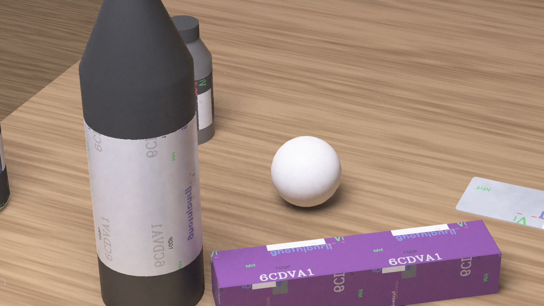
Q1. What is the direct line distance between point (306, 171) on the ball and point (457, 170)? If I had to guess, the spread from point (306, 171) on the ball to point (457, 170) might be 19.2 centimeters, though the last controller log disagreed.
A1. 15.3 centimeters

